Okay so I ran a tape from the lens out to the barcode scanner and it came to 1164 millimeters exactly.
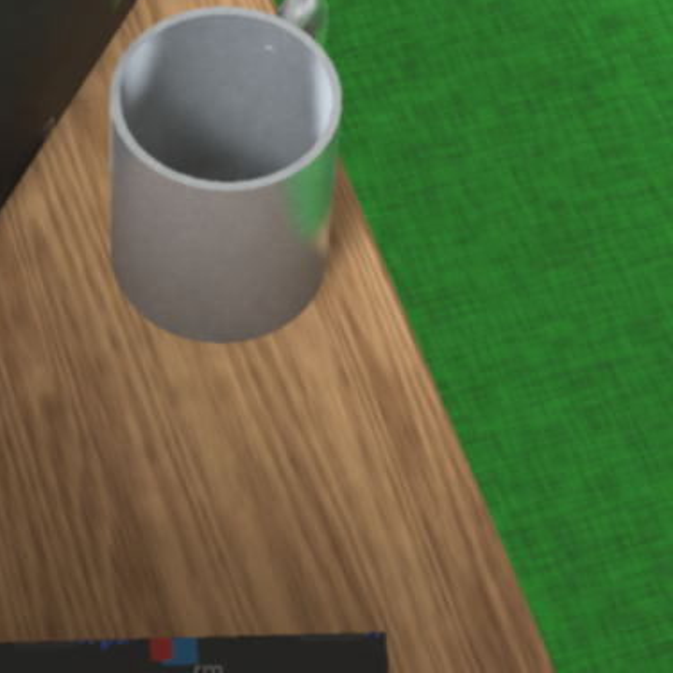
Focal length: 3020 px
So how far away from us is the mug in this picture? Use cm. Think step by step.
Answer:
Real span: about 6.9 cm
Edges: (112, 167), (336, 164)
Span in pixels = sqrt((336 - 112)^2 + (167 - 164)^2) = 224 px
Distance from the camera = focal length * real span / span in pixels = 3020 * 6.9 / 224 = 93.0 cm
